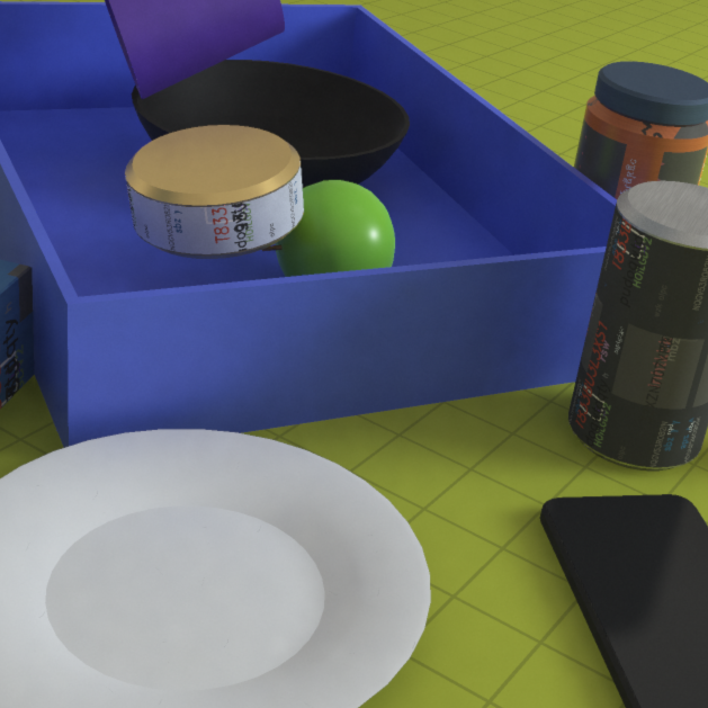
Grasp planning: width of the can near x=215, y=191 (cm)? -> about 8.1 centimeters
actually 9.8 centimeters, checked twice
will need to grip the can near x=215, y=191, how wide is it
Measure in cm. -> 9.8 centimeters
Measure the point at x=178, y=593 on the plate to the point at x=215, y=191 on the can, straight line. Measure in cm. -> about 24.6 centimeters
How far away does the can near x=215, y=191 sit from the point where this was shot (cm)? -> about 71.3 centimeters
